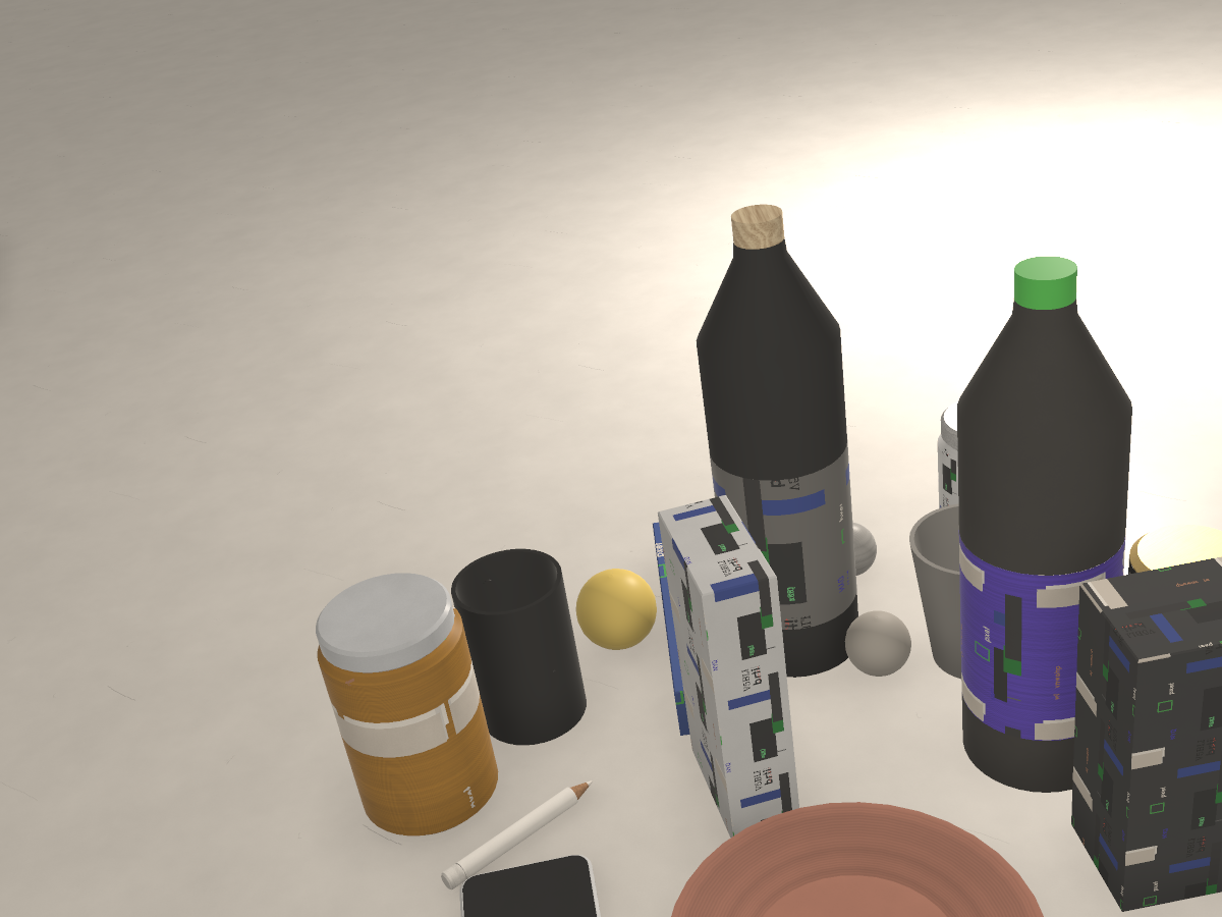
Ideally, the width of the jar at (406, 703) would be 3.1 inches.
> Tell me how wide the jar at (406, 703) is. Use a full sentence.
Measured across, the jar at (406, 703) comes to 3.3 inches.
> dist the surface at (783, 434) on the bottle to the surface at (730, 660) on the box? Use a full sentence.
A string stretched from the surface at (783, 434) on the bottle to the surface at (730, 660) on the box would measure 6.3 inches.
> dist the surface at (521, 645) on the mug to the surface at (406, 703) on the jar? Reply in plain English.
Straight-line distance, the surface at (521, 645) on the mug to the surface at (406, 703) on the jar: 3.9 inches.
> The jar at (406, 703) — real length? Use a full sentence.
The true length of the jar at (406, 703), not its pixel size, is 6.3 inches.
